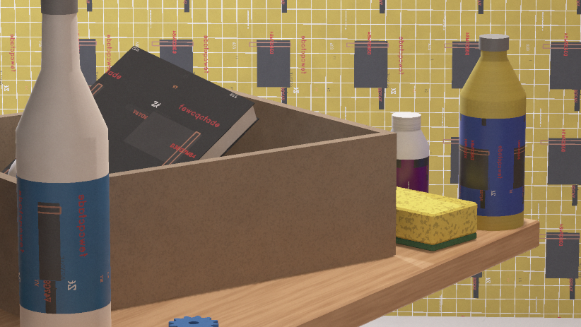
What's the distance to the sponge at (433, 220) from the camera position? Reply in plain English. The depth at the sponge at (433, 220) is 7.4 feet.
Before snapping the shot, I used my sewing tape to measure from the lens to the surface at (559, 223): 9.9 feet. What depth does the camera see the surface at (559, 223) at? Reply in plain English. The depth of the surface at (559, 223) is 9.9 feet.
